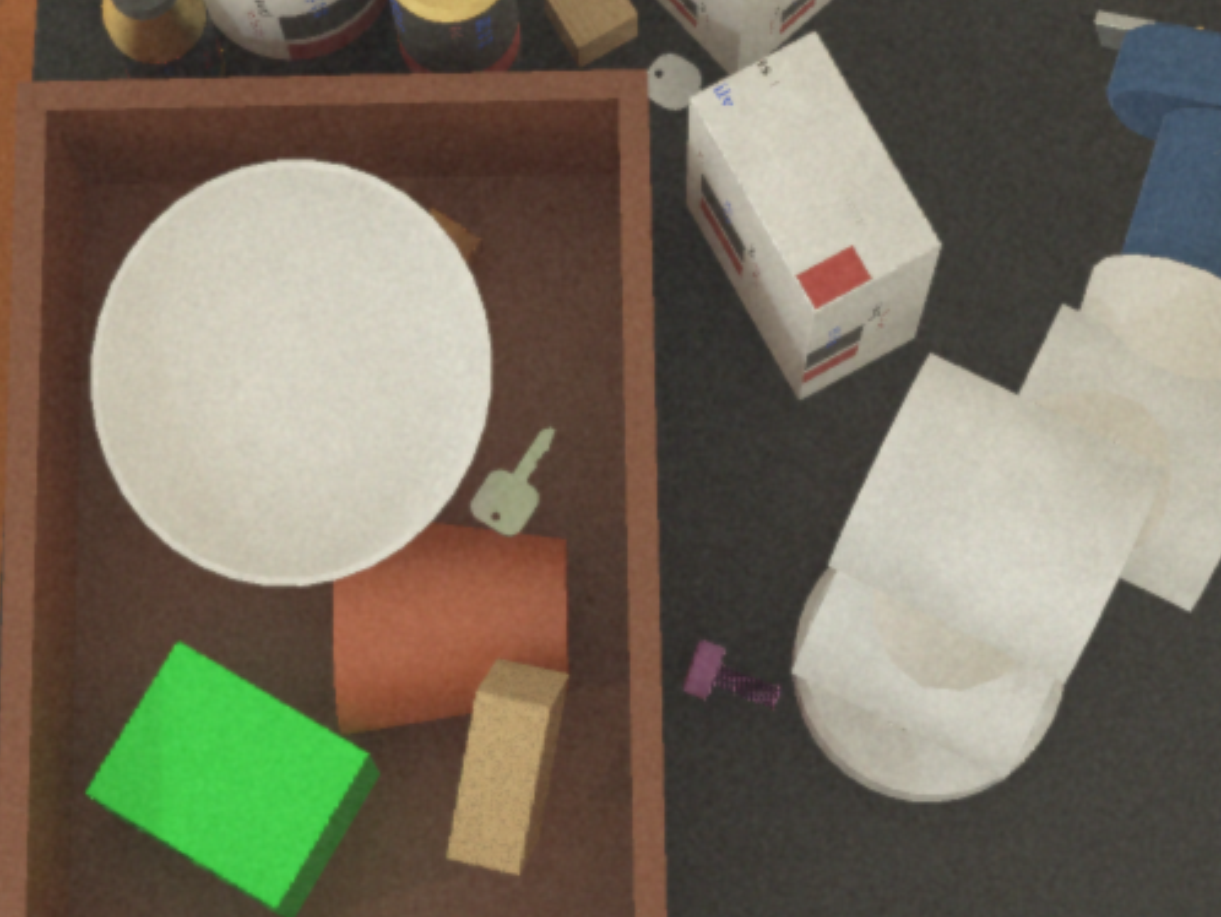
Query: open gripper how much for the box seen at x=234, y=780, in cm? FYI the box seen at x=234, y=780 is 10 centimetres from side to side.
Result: 10 centimetres.
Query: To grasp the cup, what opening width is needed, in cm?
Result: 10 centimetres.
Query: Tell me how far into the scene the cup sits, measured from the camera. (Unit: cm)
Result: 161 centimetres.
